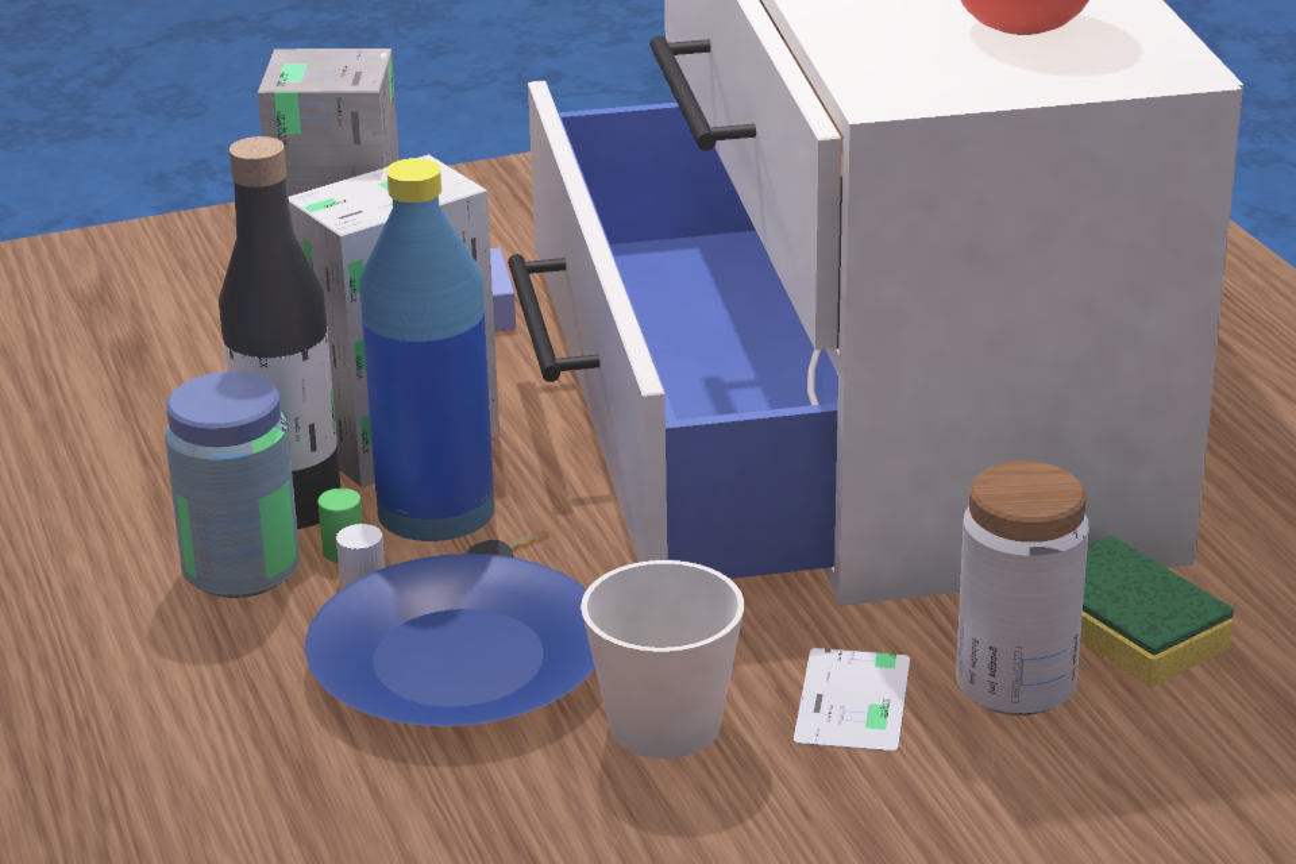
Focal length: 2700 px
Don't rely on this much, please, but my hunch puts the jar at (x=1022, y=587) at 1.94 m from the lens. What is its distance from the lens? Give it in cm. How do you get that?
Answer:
True size ≈ 13.3 cm
Edges: (1016, 715), (1029, 461)
Size in the image = √((1029 − 1016)² + (715 − 461)²) = 254 px
Distance = focal length × true size / size in the image = 2700 × 13.3 / 254 = 141.4 cm
